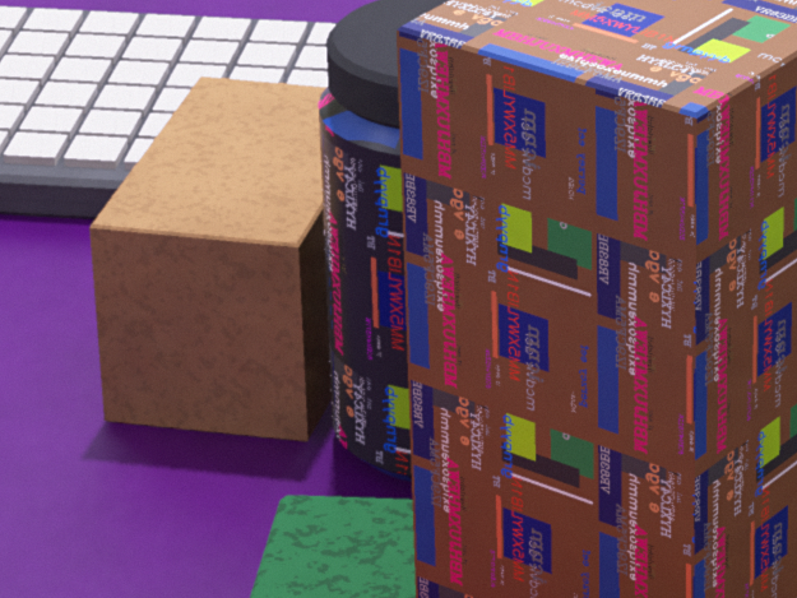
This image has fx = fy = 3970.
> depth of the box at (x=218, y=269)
42.7 in
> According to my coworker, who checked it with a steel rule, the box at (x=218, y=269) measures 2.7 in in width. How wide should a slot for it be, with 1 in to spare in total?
3.7 in
